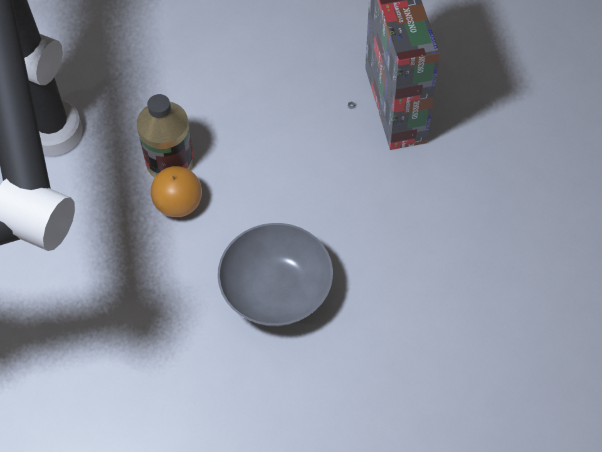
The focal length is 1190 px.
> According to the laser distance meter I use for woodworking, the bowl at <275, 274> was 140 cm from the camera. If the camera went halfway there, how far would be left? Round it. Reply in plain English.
That would be 70 cm.
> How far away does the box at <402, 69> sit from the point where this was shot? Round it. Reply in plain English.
The camera is 135 cm from the box at <402, 69>.
